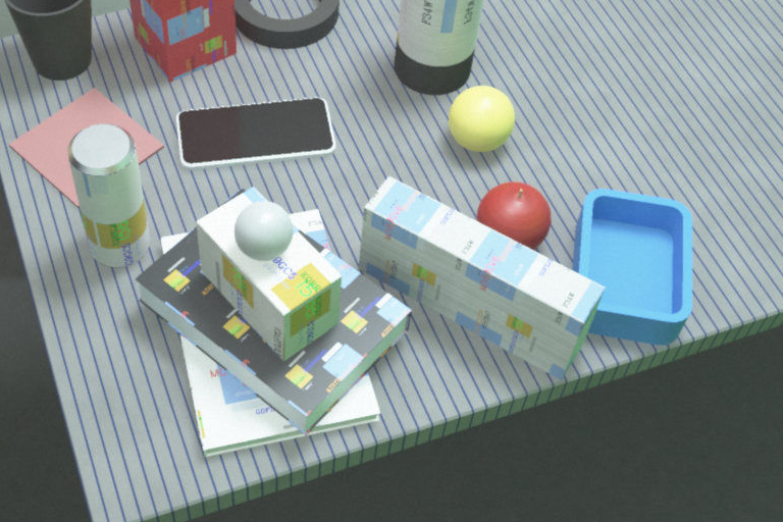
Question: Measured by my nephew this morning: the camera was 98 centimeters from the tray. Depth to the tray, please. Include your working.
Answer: Distance ≈ 98.0 cm (your figure)
No estimate is needed, so the answer is 98.0 cm.
